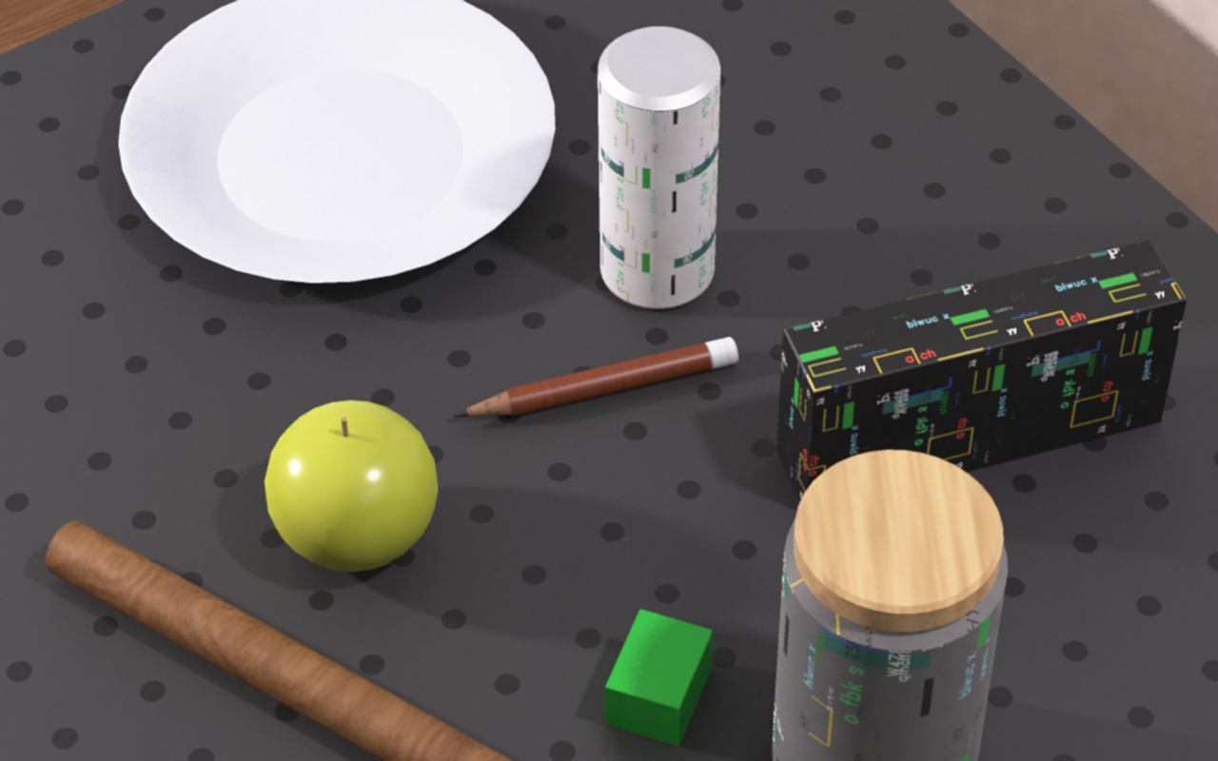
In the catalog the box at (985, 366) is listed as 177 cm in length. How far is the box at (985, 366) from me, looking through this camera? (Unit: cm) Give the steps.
177 cm can't be right, so I'll go by the picture.
True span: about 17.7 cm
Opposite edges: (779, 424), (1181, 325)
Apparent span = sqrt((1181 - 779)^2 + (424 - 325)^2) = 414 px
Focal length: about 2920 px
Depth = focal length * true span / apparent span = 2920 * 17.7 / 414 = 124.8 cm
